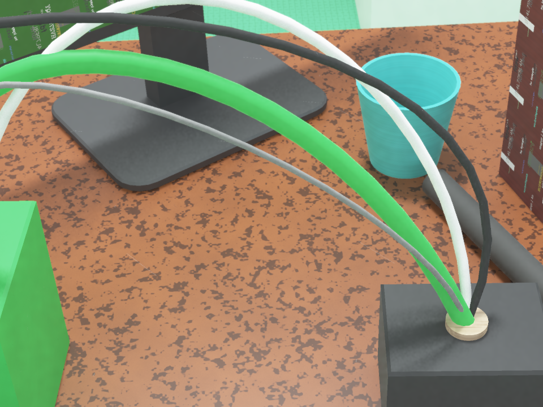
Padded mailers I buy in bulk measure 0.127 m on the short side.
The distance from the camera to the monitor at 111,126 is 0.941 m.
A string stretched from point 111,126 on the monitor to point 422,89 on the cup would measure 0.28 m.
